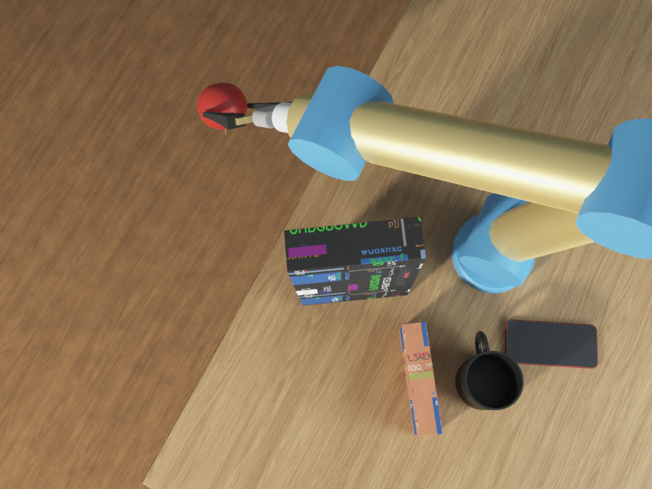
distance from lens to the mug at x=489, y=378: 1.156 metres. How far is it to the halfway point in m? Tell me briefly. Going by the figure you gave, it's 0.578 metres.
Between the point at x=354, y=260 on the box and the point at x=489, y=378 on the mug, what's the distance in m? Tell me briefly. Straight line: 0.401 metres.
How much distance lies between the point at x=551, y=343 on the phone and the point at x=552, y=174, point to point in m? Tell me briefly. 0.494 metres
